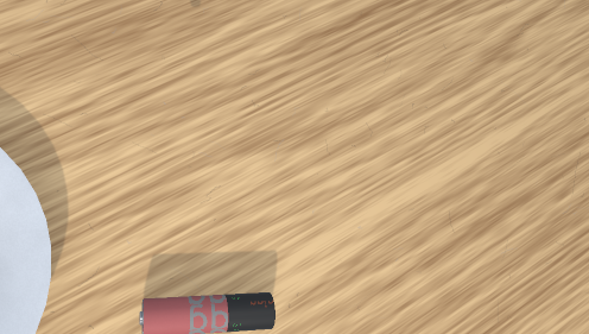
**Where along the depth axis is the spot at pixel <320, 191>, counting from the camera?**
279 millimetres

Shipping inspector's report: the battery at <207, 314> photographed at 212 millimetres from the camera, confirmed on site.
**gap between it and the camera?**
212 millimetres

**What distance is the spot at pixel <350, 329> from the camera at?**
251 millimetres

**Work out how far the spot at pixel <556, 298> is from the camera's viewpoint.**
296 millimetres

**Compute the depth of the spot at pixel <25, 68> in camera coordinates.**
215 millimetres

